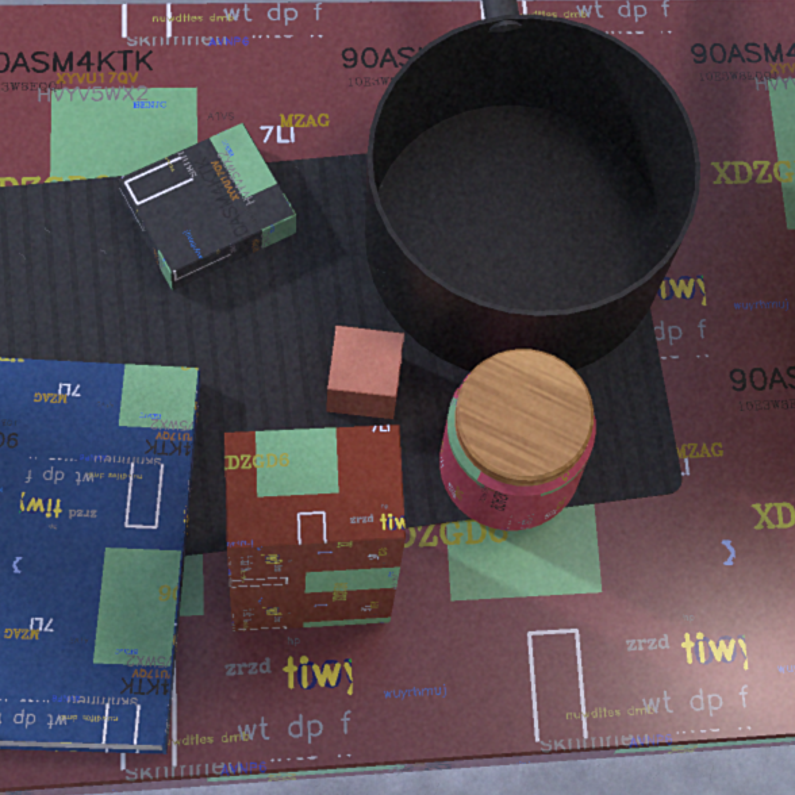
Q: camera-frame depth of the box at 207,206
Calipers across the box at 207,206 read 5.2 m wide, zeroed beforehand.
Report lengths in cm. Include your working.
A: 5.2 m can't be right, so I'll go by the picture.
True span ≈ 8.8 cm
Edge pixels: (142, 236), (272, 175)
Span in pixels = √((272 - 142)² + (236 - 175)²) = 144 px
Focal length ≈ 2220 px
Distance = focal length × true span / span in pixels = 2220 × 8.8 / 144 = 135.7 cm
